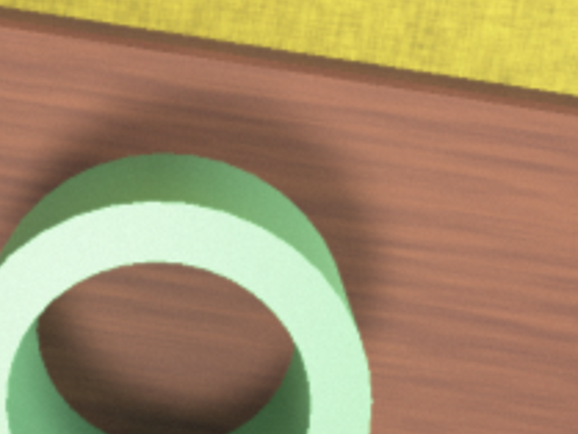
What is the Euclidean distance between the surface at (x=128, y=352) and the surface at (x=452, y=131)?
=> 11.4 centimetres
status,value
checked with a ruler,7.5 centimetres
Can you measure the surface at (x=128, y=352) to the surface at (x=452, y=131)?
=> 7.5 centimetres
